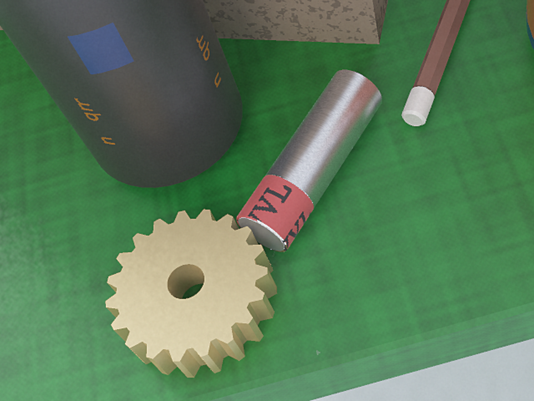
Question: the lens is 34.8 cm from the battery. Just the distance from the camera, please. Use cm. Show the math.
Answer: Distance ≈ 34.8 cm, as given
There's nothing to calculate: the depth is 34.8 cm.
